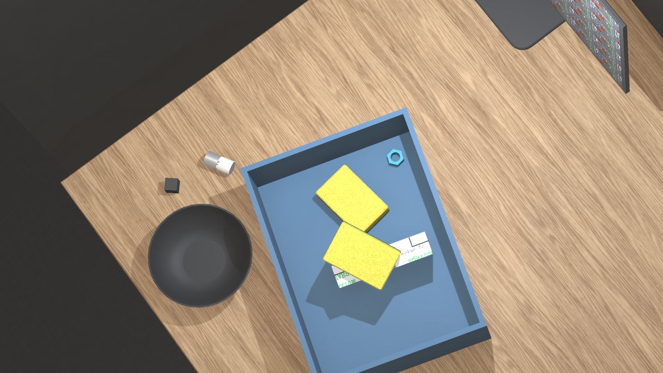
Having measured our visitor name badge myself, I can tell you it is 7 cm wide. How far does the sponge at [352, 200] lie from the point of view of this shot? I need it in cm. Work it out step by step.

Real size ~ 11.4 cm
Edges: (329, 178), (375, 224)
Apparent size = sqrt((375 - 329)**2 + (224 - 178)**2) = 65 px
Focal length ~ 2570 px
Depth = focal length * real size / apparent size = 2570 * 11.4 / 65 = 450.7 cm
